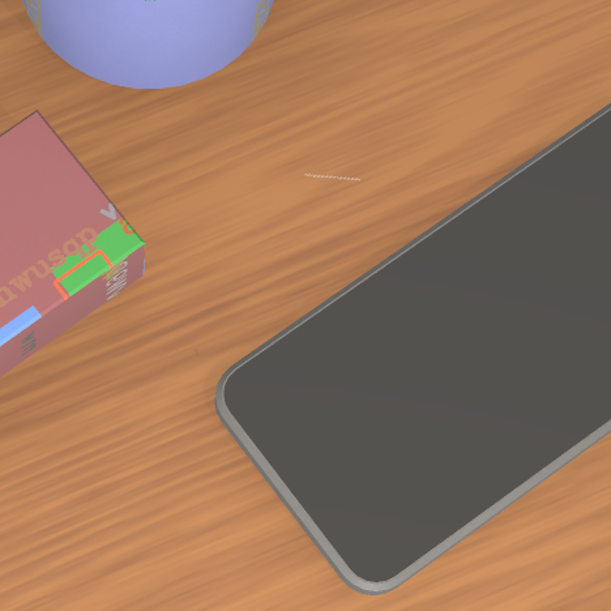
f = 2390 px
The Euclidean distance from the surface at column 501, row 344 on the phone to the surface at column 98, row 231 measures 4.3 inches.
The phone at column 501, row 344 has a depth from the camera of 24.7 inches.
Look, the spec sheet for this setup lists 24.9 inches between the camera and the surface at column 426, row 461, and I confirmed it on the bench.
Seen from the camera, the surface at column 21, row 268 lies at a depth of 24.5 inches.
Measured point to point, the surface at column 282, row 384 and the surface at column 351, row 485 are 1.3 inches apart.
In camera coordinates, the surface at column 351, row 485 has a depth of 24.8 inches.
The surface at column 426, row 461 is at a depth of 24.9 inches.
